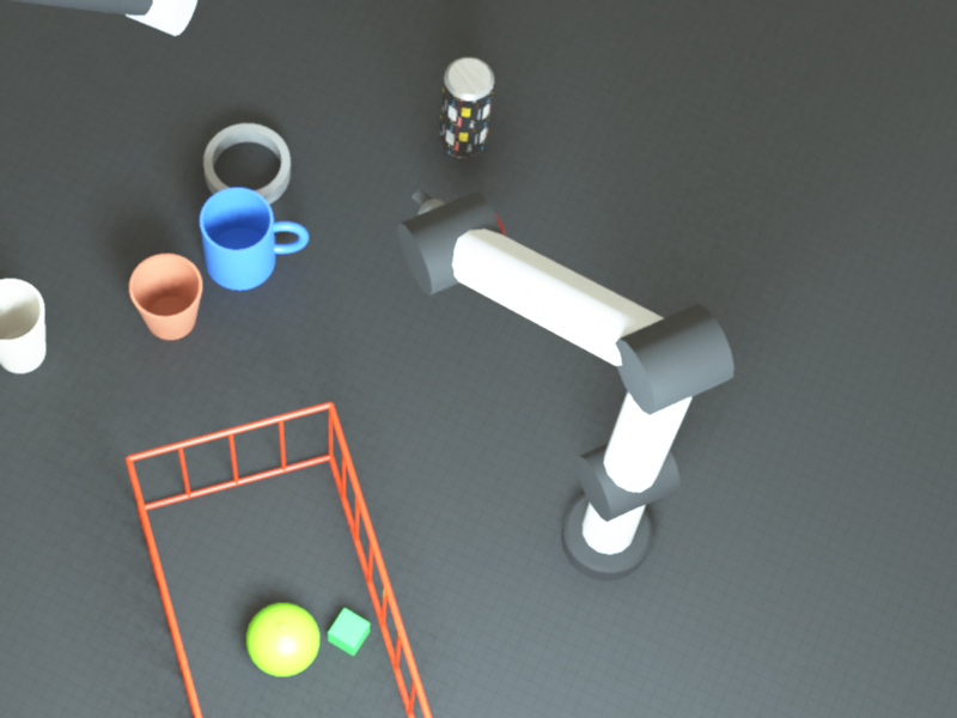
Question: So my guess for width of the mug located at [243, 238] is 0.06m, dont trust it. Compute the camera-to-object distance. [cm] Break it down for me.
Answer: Physical span ~ 9.1 cm
Edges: (206, 265), (271, 210)
Apparent span = sqrt((271 - 206)**2 + (265 - 210)**2) = 85 px
Focal length ~ 2160 px
Distance = focal length * physical span / apparent span = 2160 * 9.1 / 85 = 231.2 cm
